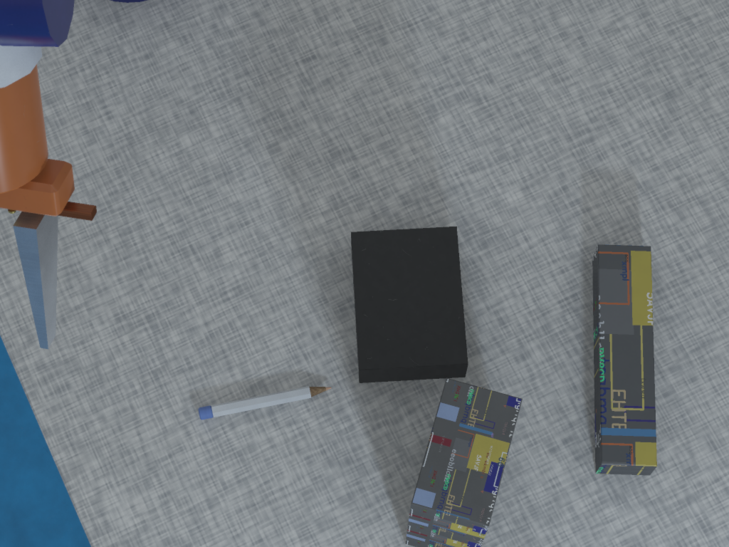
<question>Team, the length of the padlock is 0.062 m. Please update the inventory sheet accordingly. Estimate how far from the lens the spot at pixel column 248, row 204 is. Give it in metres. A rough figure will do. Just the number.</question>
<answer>1.4</answer>
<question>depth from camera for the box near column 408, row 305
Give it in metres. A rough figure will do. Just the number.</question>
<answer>1.4</answer>
